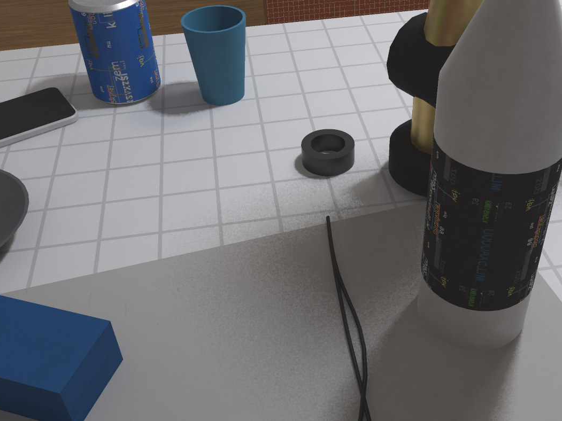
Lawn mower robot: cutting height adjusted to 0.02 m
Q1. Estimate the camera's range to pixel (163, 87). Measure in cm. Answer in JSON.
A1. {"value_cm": 77}

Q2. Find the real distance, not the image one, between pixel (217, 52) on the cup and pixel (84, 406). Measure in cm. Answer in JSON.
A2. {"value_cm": 37.8}

